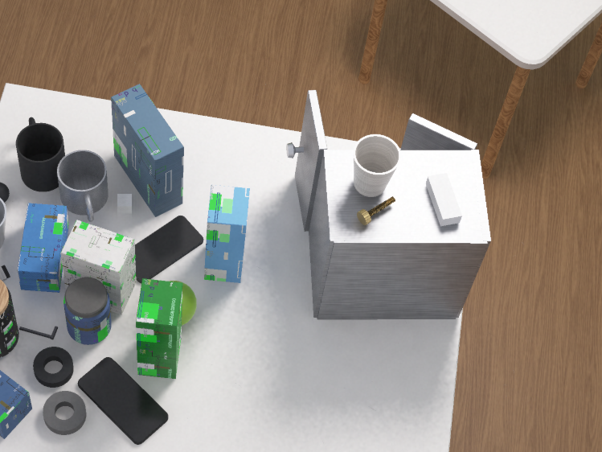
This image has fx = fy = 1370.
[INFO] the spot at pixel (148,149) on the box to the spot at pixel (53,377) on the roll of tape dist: 1.3ft
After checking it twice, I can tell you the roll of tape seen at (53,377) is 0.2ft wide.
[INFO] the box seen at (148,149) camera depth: 6.9ft
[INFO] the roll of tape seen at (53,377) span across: 0.2ft
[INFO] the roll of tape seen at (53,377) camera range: 6.8ft
